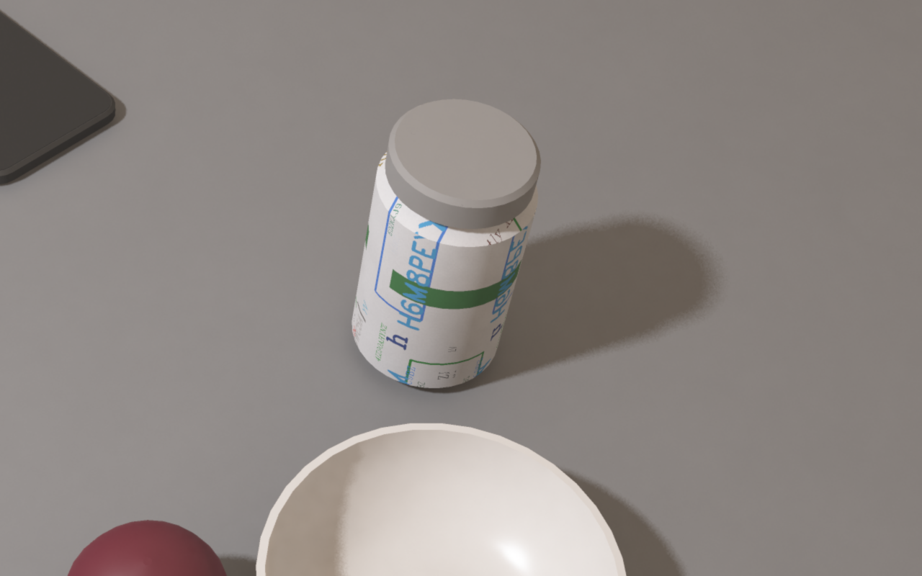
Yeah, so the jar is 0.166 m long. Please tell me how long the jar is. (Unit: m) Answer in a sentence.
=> No need to estimate: it's 0.166 m.
